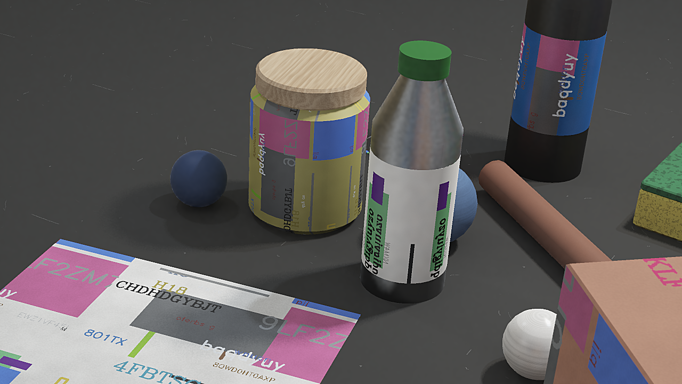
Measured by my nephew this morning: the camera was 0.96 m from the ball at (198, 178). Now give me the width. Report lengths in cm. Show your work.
Distance = 96.0 cm (from the question)
Edge pixels: (170, 178), (227, 178)
Apparent span = 227 - 170 = 57 px
Focal length ~ 1090 px
Real span = distance * apparent span / focal length = 96.0 * 57 / 1090 = 5.0 cm
